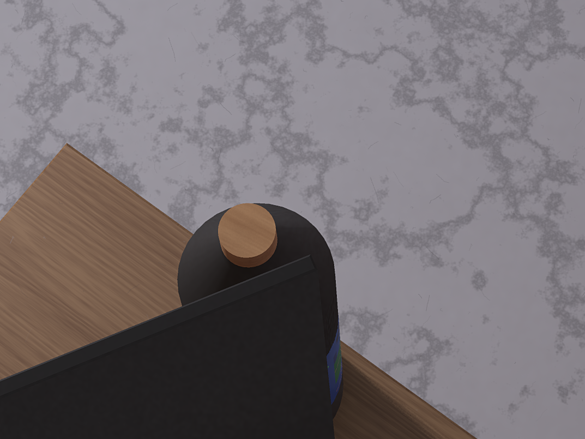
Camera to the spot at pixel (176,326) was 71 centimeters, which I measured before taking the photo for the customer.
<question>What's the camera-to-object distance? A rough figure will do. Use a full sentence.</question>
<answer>Seen from the camera, the spot at pixel (176,326) lies at a depth of 71 centimeters.</answer>
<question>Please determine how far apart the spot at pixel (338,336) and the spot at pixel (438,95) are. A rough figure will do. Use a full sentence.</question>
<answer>The straight-line distance between the spot at pixel (338,336) and the spot at pixel (438,95) is 101 centimeters.</answer>
